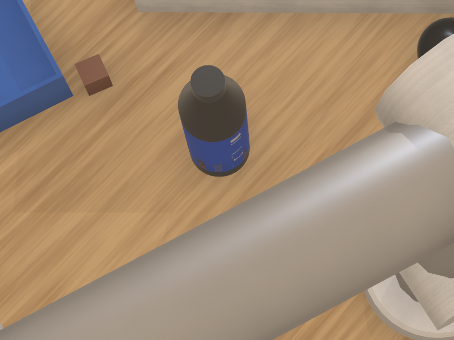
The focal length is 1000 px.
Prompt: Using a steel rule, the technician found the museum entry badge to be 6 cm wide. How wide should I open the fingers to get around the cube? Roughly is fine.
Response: 3 cm

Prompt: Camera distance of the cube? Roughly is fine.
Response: 102 cm

